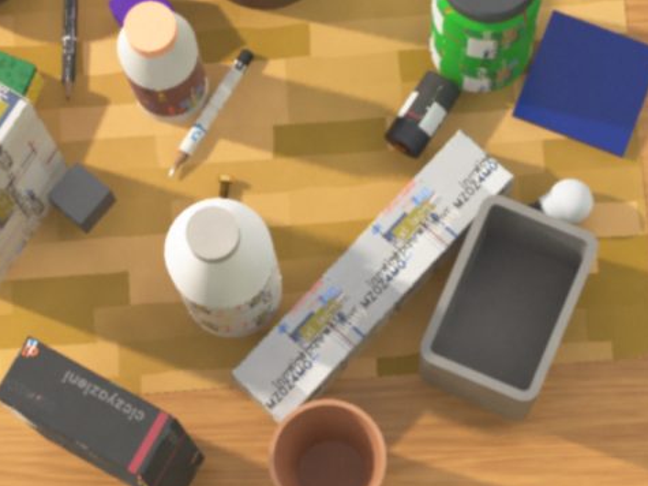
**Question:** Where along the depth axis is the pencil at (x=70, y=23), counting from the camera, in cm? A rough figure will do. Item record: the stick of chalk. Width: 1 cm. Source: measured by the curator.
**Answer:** 135 cm

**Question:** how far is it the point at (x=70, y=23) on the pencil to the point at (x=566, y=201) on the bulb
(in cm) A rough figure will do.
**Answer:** 33 cm

